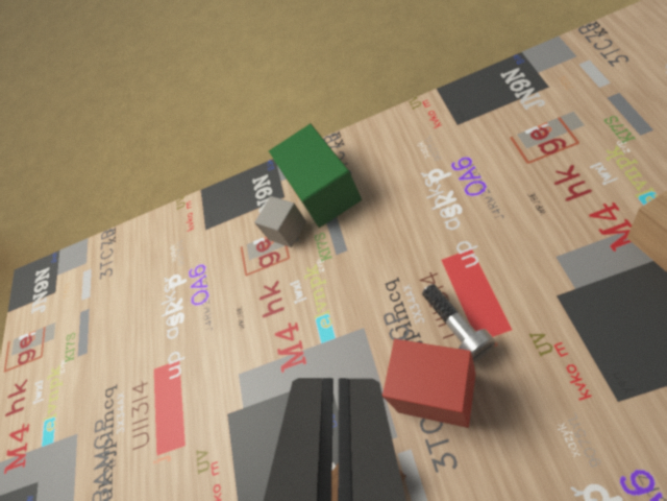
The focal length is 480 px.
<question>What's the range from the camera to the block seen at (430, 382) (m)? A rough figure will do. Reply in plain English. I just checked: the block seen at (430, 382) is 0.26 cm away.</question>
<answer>Roughly 0.26 meters. The 0.26 cm figure must have the wrong number or unit.</answer>
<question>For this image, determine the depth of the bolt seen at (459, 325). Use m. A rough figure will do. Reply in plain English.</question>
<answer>The bolt seen at (459, 325) sits about 0.3 meters away.</answer>
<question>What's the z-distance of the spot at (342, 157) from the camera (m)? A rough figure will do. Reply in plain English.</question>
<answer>The spot at (342, 157) sits about 0.42 meters away.</answer>
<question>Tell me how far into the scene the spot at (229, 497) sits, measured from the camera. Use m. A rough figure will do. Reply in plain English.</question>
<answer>Roughly 0.31 meters from the viewpoint.</answer>
